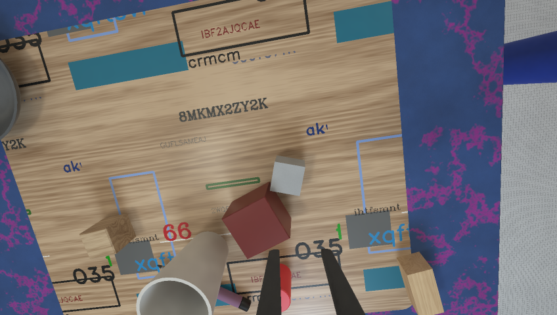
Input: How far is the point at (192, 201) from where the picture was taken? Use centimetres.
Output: 34.4 cm
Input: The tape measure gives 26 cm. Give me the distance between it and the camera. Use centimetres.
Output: 26 cm
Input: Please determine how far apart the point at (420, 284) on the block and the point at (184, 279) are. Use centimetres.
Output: 18.3 cm
